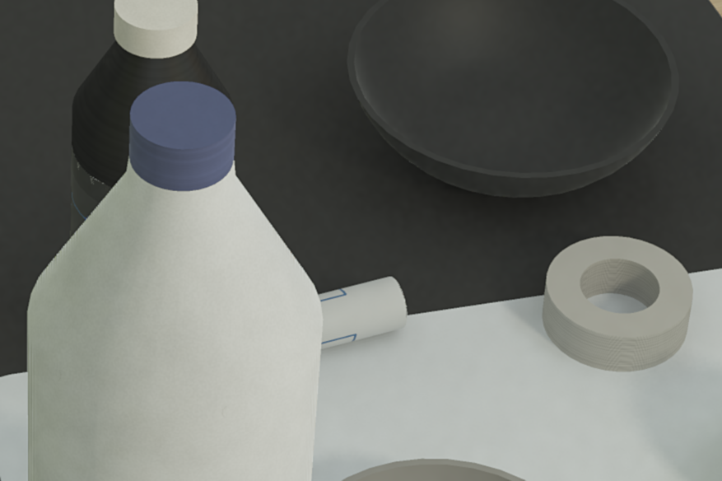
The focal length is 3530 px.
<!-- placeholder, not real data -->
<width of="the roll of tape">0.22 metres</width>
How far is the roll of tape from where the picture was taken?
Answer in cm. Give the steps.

True size ≈ 5.8 cm
Endpoints: (544, 294), (689, 313)
Size in pixels = √((689 − 544)² + (313 − 294)²) = 146 px
Distance from the camera = focal length × true size ÷ size in pixels = 3530 × 5.8 ÷ 146 = 140.2 cm
